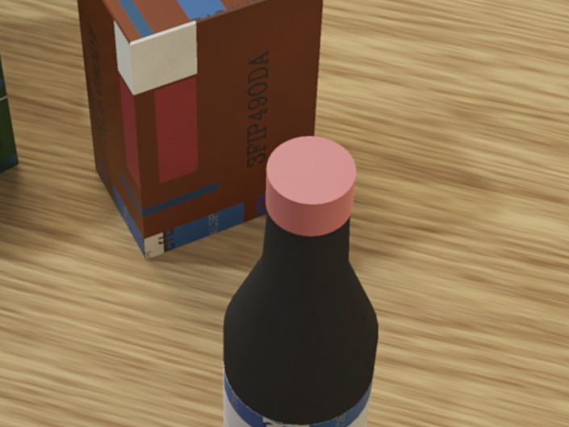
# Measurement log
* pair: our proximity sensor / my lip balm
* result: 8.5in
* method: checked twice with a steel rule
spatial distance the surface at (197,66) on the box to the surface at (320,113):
6.7in
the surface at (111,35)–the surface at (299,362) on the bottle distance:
7.8in
